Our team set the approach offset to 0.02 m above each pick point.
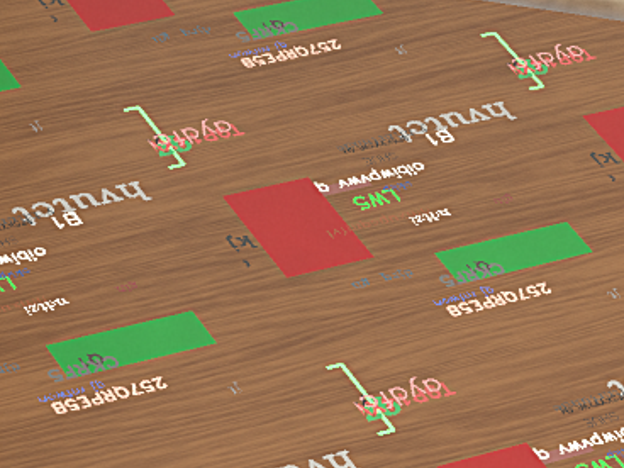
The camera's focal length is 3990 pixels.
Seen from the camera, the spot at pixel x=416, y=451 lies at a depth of 2.54 m.
